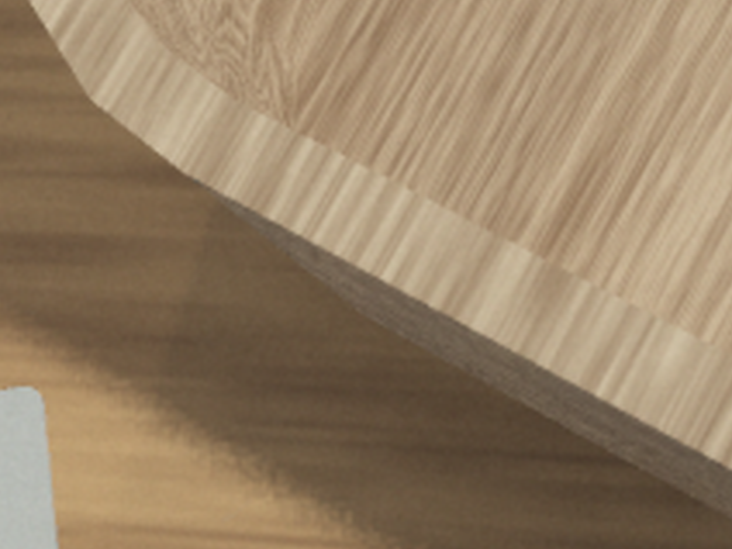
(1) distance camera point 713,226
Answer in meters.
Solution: 0.183 m.
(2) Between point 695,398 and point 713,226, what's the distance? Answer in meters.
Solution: 0.088 m.
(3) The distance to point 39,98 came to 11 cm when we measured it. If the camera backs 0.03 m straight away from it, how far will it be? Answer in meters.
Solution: 0.14 m.
